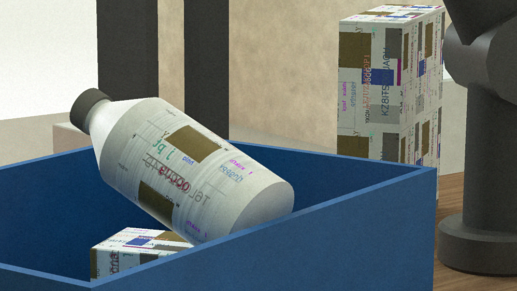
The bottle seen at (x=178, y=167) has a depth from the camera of 36.8 inches.
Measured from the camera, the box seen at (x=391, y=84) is 50.9 inches away.
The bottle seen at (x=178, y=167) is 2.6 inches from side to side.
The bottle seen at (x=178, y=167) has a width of 2.6 inches.
